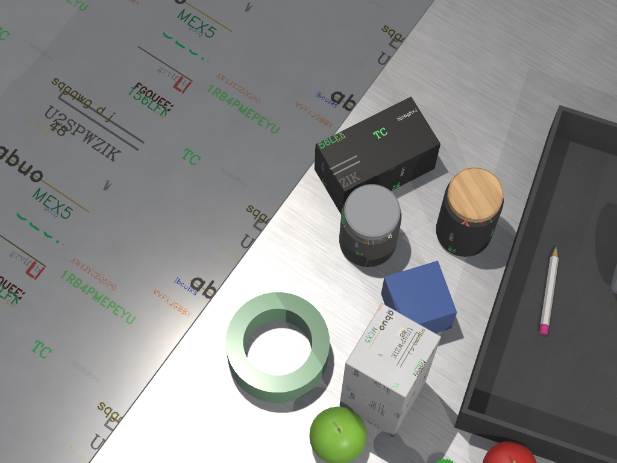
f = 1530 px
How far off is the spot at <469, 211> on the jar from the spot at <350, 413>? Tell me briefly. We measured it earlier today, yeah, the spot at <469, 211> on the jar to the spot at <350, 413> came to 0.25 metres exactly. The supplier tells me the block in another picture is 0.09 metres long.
0.25 metres

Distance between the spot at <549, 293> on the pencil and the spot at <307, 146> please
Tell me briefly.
0.84 metres

